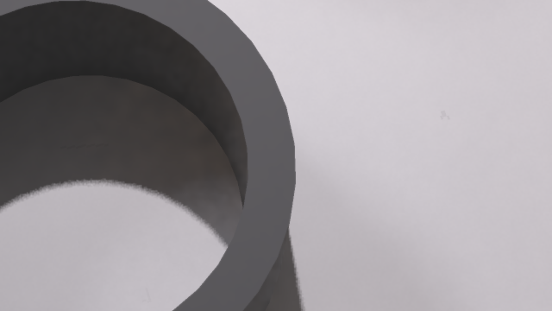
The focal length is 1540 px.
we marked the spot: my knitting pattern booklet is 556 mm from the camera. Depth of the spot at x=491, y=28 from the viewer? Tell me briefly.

Close to 388 mm.

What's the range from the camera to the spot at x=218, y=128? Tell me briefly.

Looks like 366 mm.

